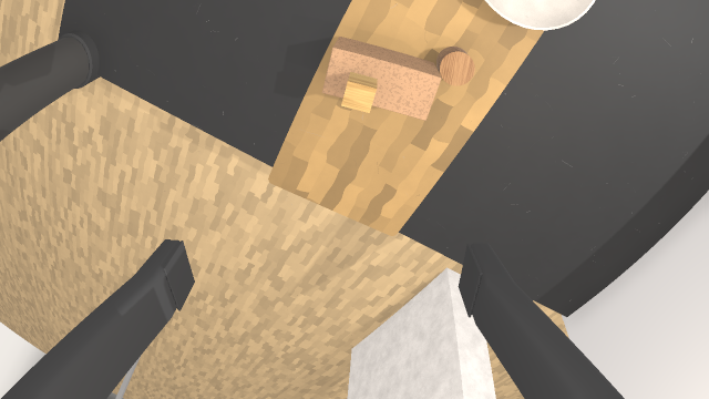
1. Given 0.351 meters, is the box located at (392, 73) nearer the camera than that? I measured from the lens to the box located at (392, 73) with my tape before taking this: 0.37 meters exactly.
nope
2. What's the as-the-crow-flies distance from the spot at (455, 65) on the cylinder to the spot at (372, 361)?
roughly 1.609 meters
